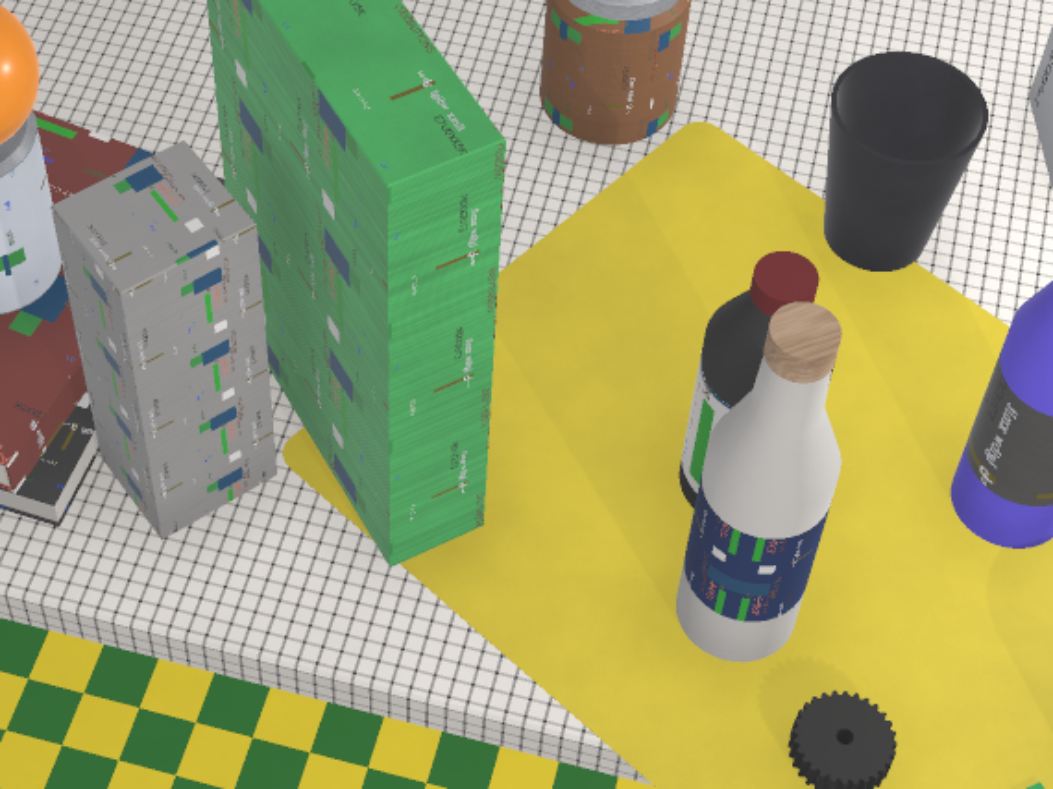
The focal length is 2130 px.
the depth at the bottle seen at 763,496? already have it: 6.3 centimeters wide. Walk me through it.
True size ~ 6.3 cm (from the question)
Edges: (704, 462), (830, 499)
Apparent size = sqrt((830 - 704)**2 + (499 - 462)**2) = 131 px
Depth = focal length * true size / apparent size = 2130 * 6.3 / 131 = 102.4 cm
